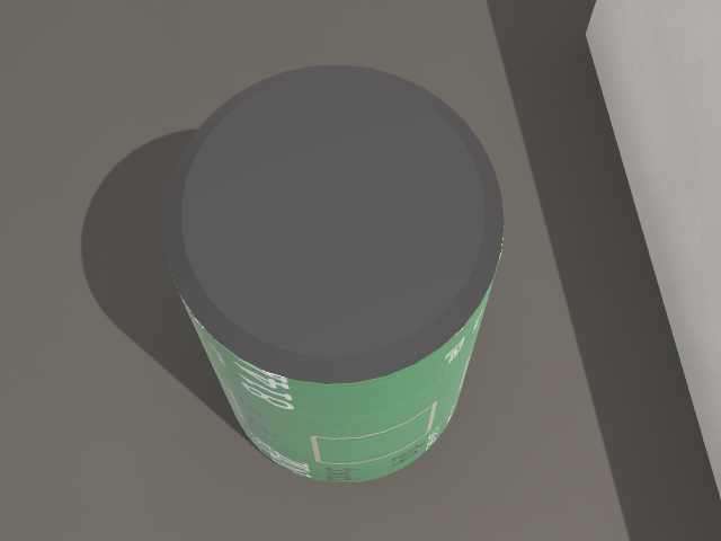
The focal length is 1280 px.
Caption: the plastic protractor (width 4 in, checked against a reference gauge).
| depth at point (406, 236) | 10 in |
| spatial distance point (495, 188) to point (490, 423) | 5 in |
